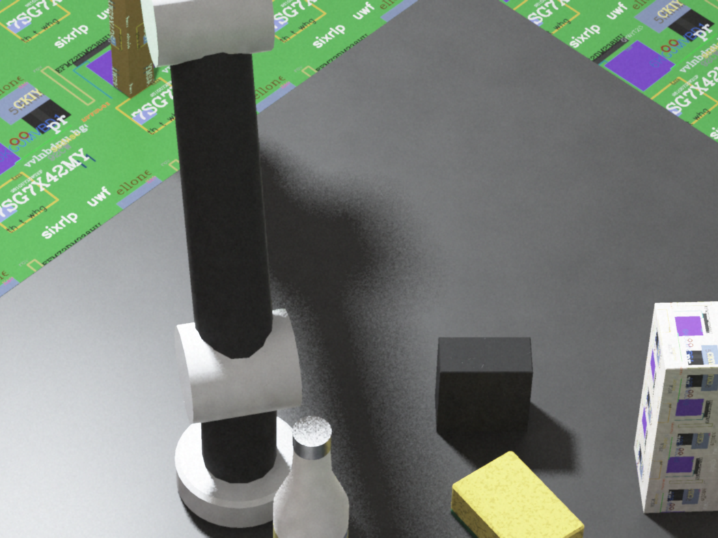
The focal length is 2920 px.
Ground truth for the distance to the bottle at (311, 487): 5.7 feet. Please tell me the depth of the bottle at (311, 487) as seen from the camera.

5.7 feet.

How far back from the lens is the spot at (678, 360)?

About 5.9 feet.

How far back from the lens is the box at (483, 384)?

About 6.3 feet.

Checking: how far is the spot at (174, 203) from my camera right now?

About 6.8 feet.

